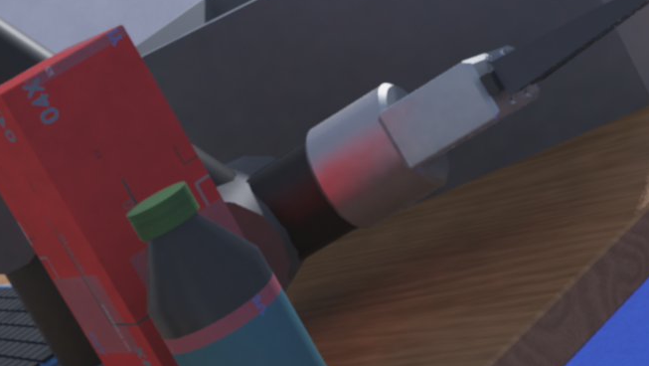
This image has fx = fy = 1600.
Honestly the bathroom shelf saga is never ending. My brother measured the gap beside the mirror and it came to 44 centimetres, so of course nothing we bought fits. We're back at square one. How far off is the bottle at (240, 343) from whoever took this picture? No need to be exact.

Roughly 71 centimetres from the viewpoint.

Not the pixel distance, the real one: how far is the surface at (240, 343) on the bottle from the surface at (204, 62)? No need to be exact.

40 centimetres

